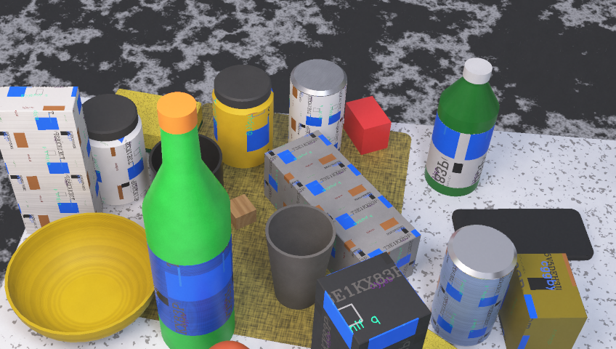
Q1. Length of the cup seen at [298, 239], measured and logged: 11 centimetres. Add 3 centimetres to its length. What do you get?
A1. 14 centimetres

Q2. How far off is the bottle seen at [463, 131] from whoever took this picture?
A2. 90.9 centimetres

